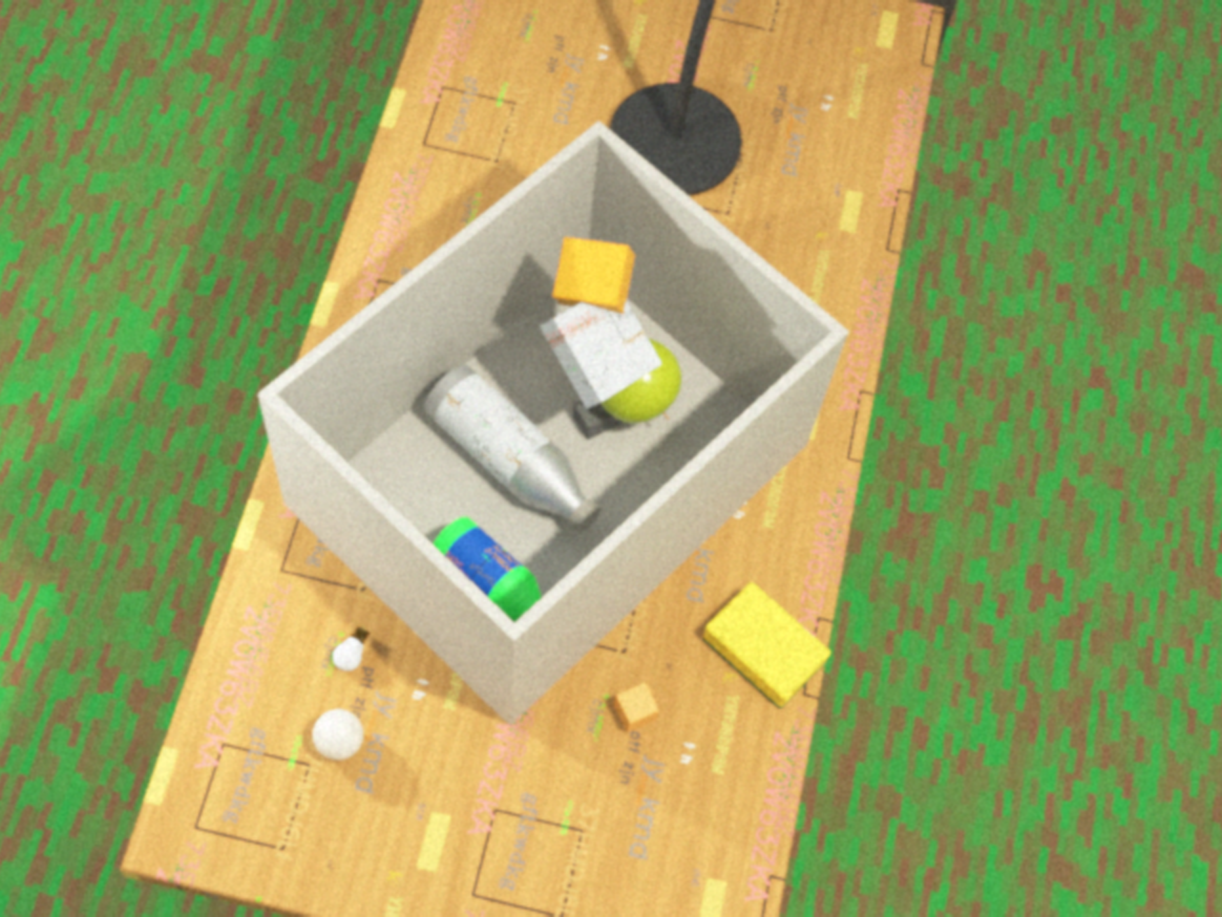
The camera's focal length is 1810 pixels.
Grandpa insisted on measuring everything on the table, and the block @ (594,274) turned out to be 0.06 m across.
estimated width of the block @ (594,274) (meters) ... 0.06
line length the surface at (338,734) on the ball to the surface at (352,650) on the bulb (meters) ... 0.08
